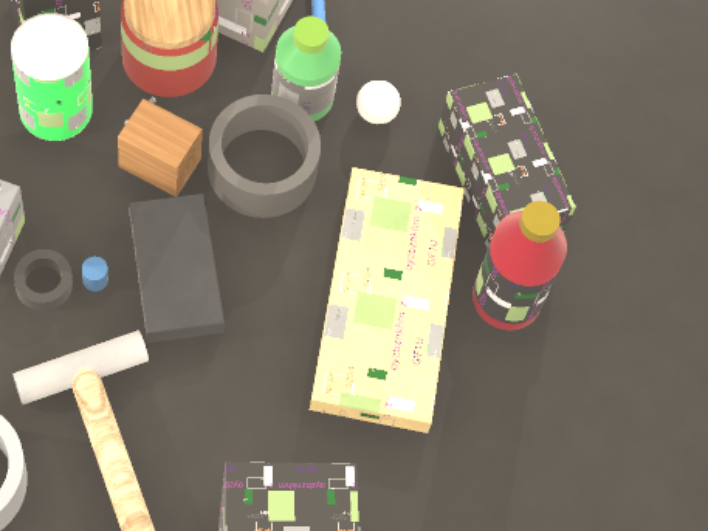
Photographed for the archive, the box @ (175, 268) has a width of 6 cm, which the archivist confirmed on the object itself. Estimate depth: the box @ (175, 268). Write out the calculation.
True size ≈ 6.0 cm (from the question)
Edges: (139, 273), (214, 262)
Apparent size = √((214 − 139)² + (273 − 262)²) = 76 px
Focal length ≈ 1840 px
Depth = focal length × true size ÷ apparent size = 1840 × 6.0 ÷ 76 = 145.3 cm
